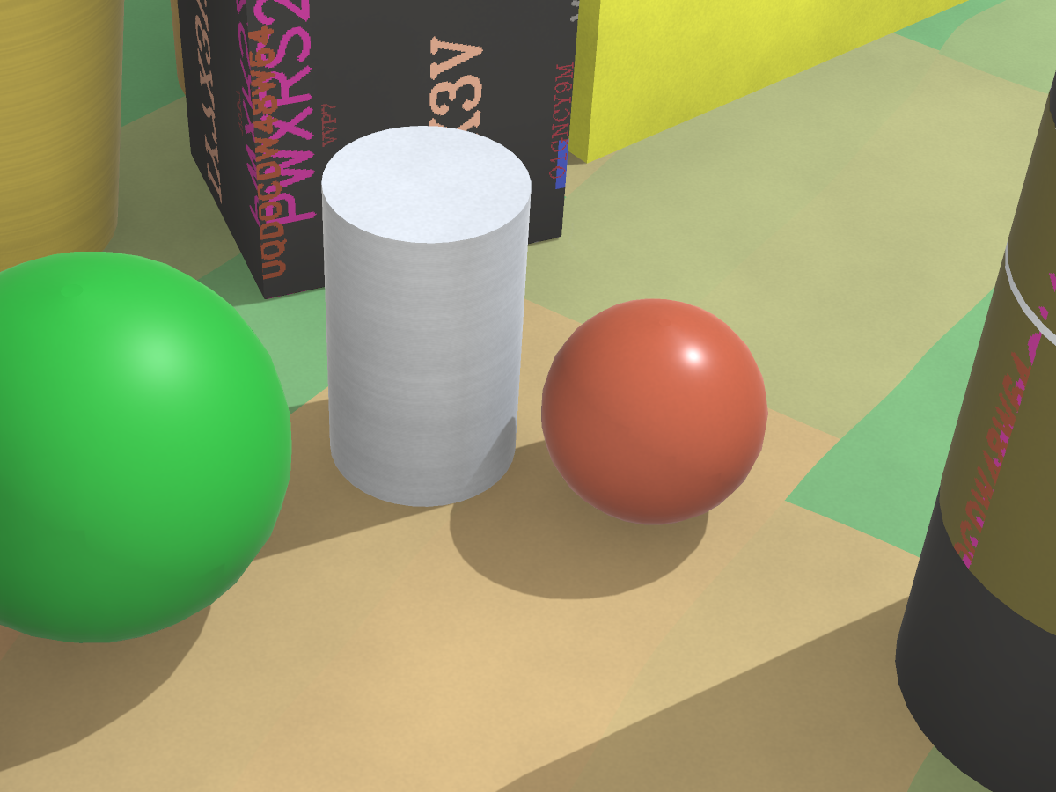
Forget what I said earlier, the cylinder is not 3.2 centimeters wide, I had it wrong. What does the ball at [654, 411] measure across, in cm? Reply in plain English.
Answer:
Something like 4.2 centimeters.
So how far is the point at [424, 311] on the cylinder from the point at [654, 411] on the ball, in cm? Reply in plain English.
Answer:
Close to 4.4 centimeters.
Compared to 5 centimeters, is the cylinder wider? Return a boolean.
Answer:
False
